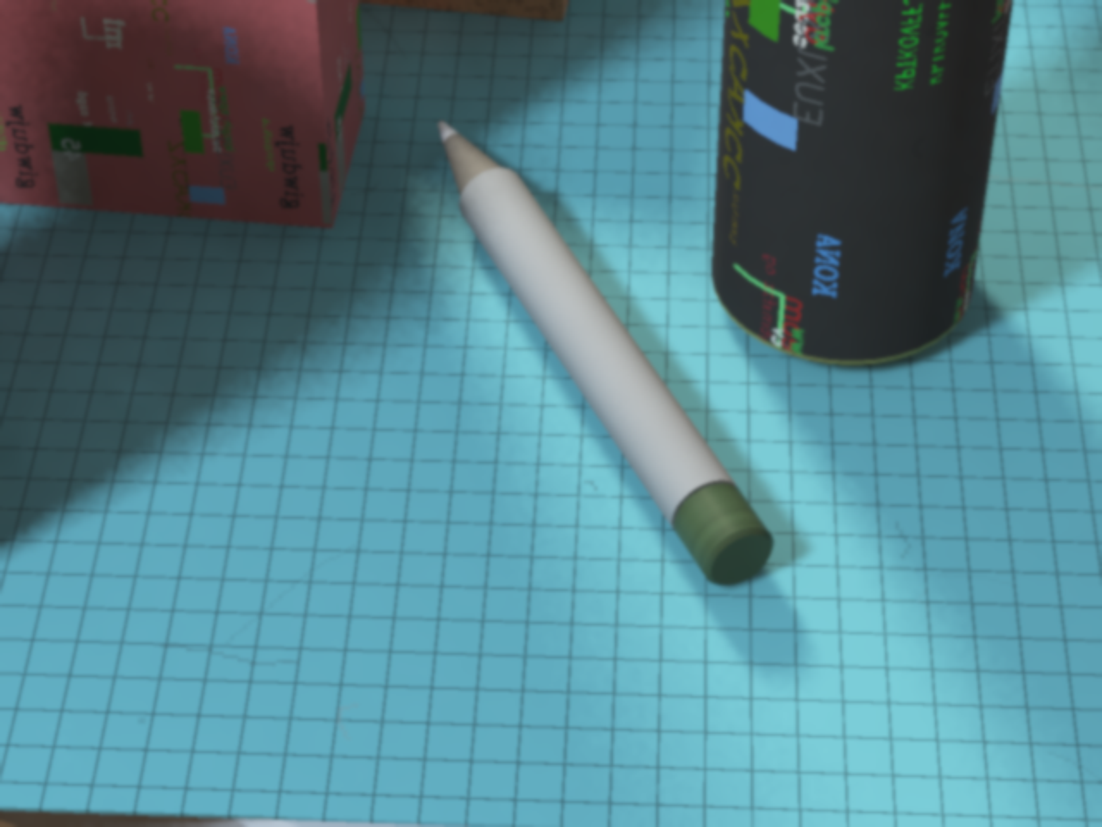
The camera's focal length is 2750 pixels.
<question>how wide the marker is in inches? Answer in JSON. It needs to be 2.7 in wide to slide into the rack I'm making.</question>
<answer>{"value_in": 0.6}</answer>
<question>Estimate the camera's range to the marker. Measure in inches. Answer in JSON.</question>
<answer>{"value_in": 20.7}</answer>
